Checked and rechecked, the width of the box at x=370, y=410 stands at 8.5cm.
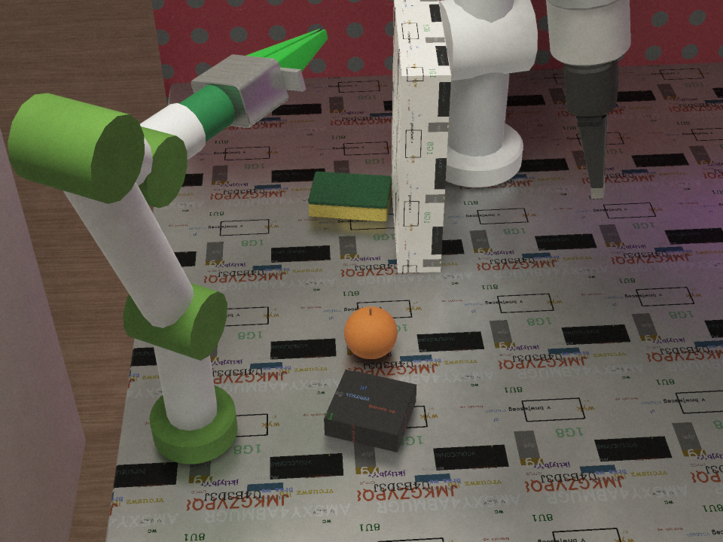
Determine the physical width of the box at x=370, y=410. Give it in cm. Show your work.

Physical span = 8.5 cm (your figure)
Answer: 8.5 cm
